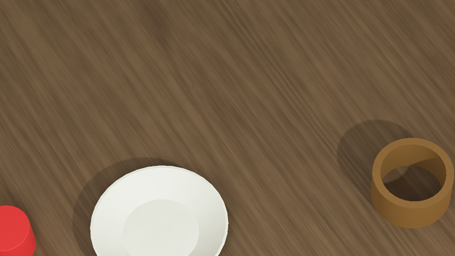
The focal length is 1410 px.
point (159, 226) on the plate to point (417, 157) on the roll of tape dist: 0.31 m.
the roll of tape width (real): 0.09 m.
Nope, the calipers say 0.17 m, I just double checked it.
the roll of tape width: 0.17 m.
